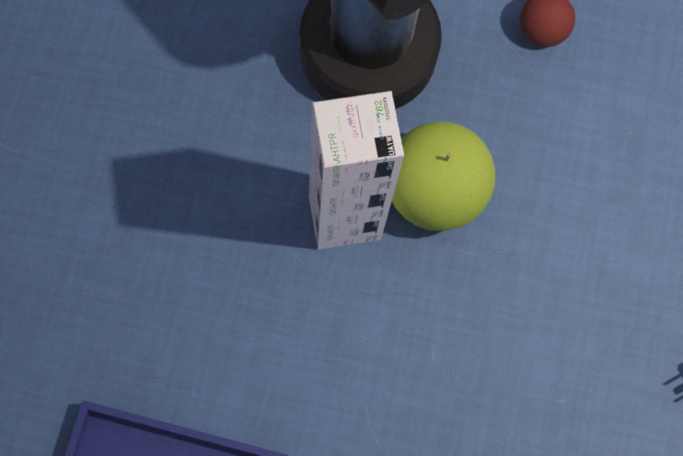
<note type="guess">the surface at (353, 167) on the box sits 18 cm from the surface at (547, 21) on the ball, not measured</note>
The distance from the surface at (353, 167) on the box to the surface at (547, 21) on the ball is 25 cm.
